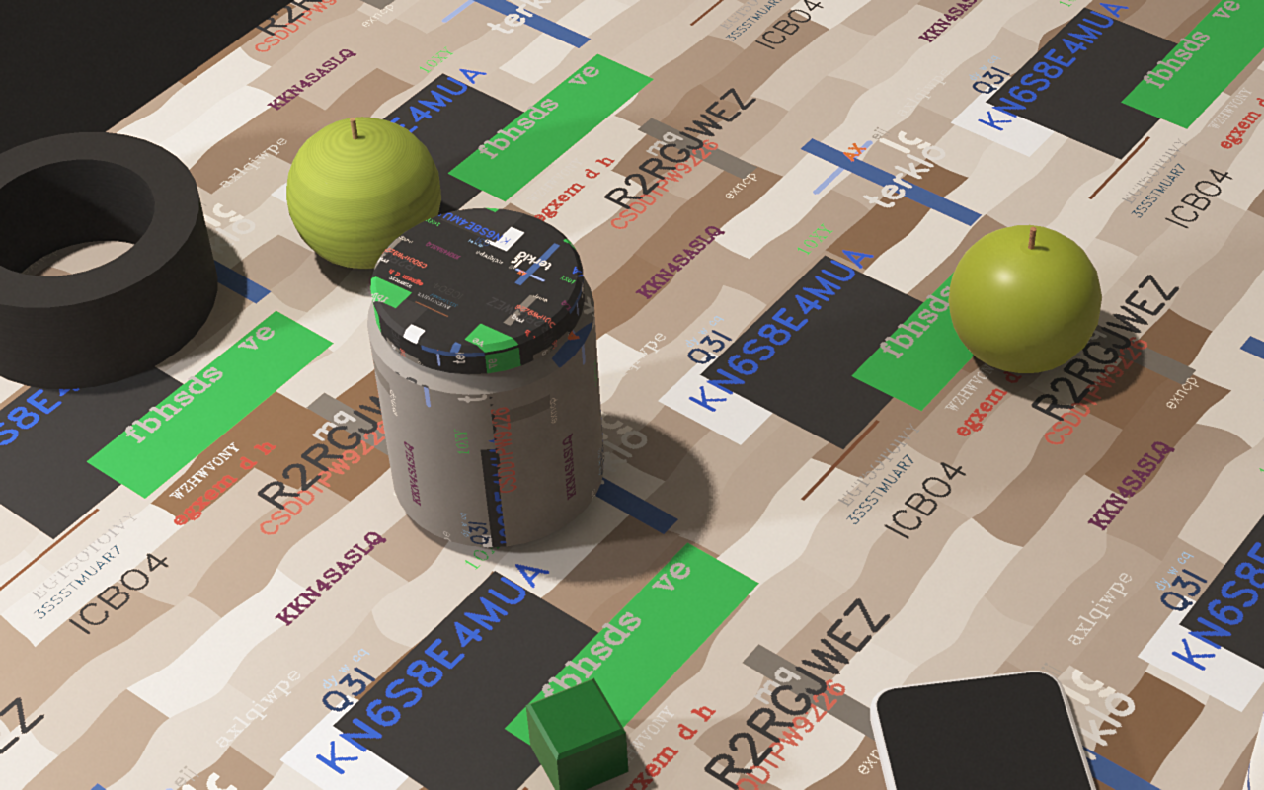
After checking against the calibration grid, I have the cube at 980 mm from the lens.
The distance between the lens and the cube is 980 mm.
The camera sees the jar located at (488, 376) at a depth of 1016 mm.
